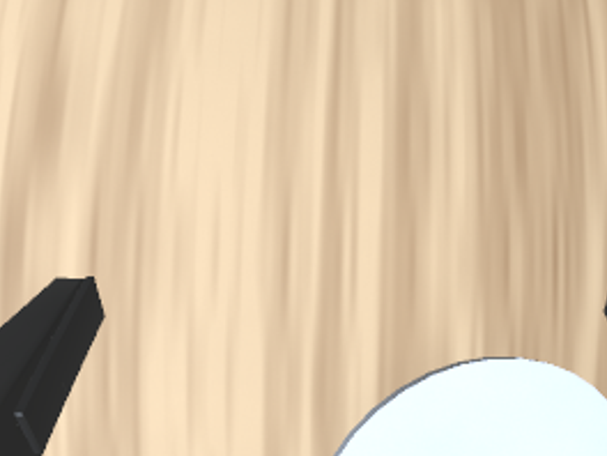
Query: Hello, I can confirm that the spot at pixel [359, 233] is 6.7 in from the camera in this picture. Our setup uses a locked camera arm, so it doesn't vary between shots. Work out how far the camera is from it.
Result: It's 6.7 in away.
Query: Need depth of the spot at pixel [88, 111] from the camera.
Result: 6.4 in from the camera.
